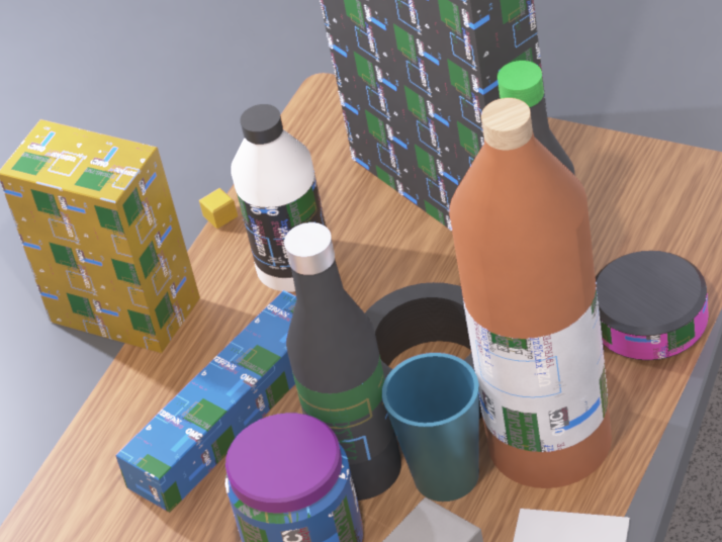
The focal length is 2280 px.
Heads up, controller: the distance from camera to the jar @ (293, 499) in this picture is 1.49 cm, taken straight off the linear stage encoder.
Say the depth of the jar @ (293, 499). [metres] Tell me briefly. It looks closer to 1.49 metres, so I'd double-check that 1.49 cm.
